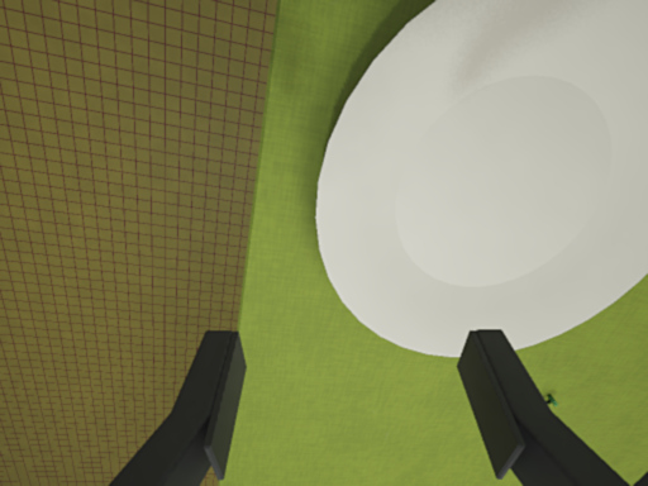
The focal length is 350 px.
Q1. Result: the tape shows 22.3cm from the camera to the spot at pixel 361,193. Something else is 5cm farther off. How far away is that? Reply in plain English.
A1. That comes to 27.3cm.

